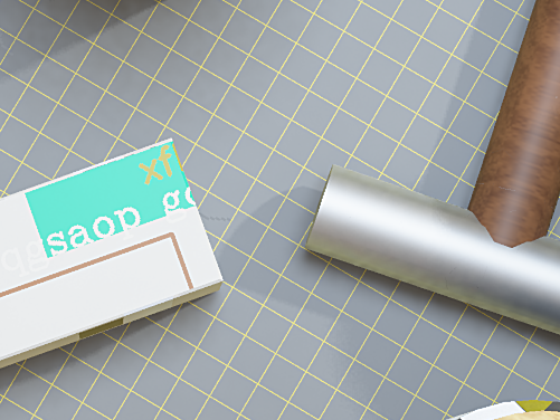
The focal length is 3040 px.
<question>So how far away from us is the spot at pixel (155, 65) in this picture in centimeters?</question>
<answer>Approximately 93.3 centimeters</answer>
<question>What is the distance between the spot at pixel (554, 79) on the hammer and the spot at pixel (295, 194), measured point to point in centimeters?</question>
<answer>Approximately 8.6 centimeters</answer>
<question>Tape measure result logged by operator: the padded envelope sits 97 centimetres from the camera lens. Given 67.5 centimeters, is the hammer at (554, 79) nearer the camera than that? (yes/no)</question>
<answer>No</answer>
